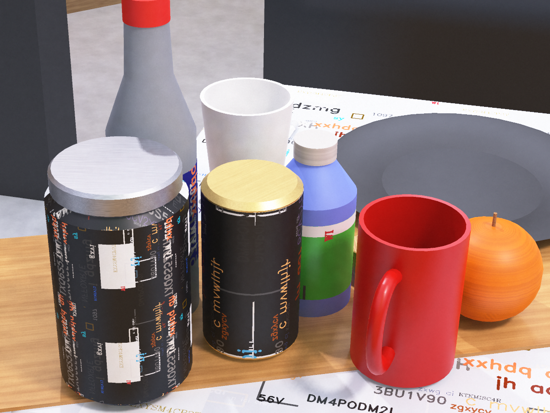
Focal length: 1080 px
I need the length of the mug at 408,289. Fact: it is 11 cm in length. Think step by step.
Real size ~ 11.0 cm, as given
There's nothing to calculate: the length is 11.0 cm.
